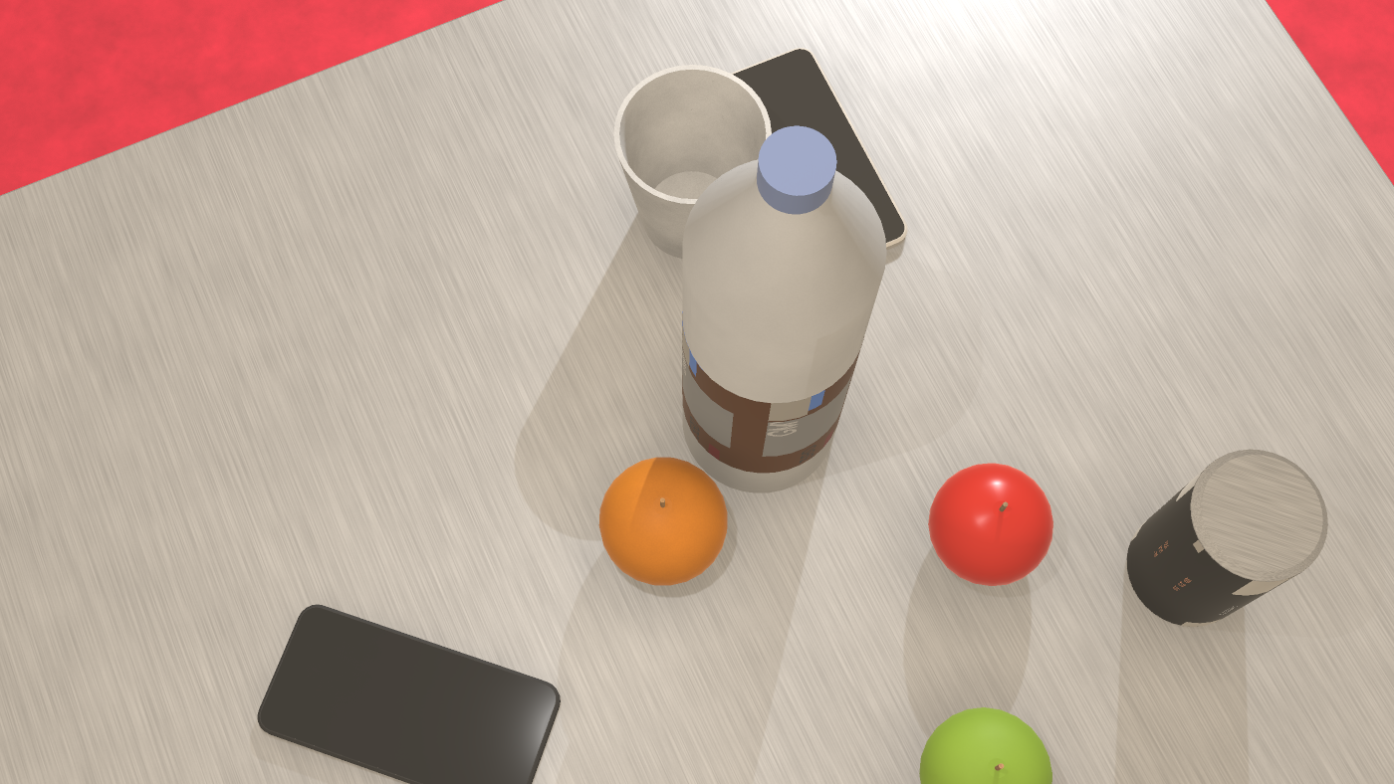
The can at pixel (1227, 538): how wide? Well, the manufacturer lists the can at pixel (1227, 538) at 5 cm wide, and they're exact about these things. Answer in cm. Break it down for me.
Actual size = 5.0 cm (as stated)
There's nothing to calculate: the width is 5.0 cm.
